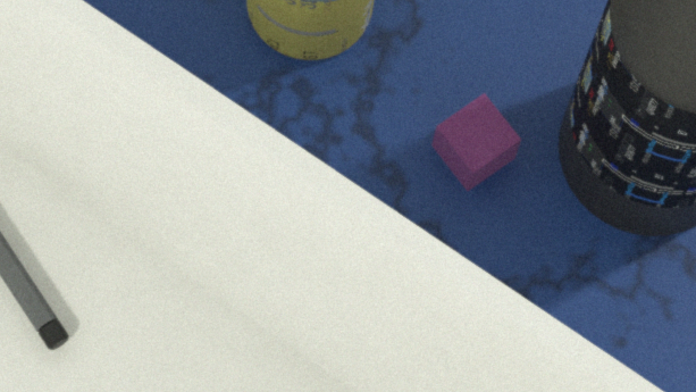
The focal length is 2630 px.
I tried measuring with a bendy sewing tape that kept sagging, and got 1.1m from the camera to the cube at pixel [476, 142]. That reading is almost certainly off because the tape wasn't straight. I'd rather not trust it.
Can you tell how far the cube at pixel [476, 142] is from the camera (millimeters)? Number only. 1071
